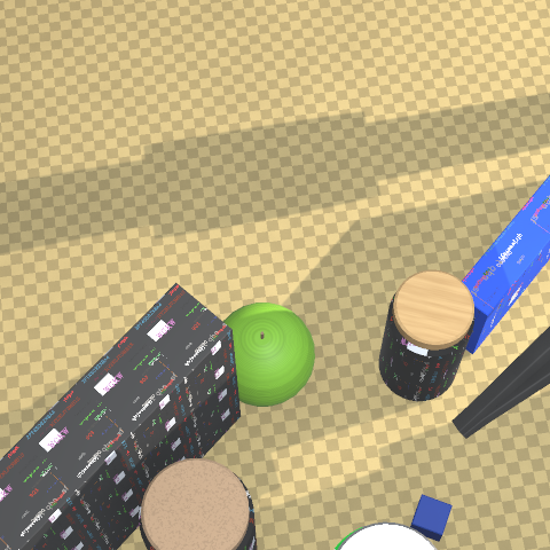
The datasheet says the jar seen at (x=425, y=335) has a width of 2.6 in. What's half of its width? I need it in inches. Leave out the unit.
1.3

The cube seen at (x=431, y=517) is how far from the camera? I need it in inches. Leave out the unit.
42.8

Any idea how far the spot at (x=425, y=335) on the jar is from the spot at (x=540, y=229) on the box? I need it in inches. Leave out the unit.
6.5

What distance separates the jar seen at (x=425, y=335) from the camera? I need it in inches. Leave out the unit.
40.4

